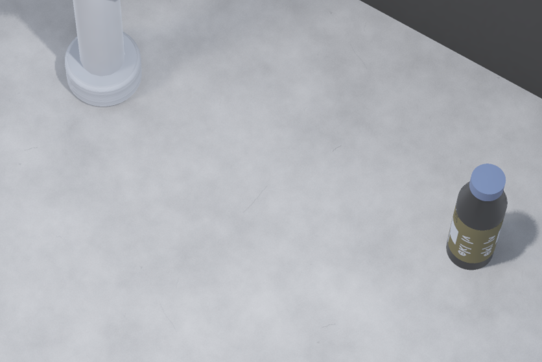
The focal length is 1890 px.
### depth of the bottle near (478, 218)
roughly 1.66 m

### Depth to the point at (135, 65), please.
roughly 1.8 m

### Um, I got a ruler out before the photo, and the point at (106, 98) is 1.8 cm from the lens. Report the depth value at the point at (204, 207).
roughly 1.77 m

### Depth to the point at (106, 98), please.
I think there's been a mix-up: it looks like 1.8 m, not 1.8 cm.

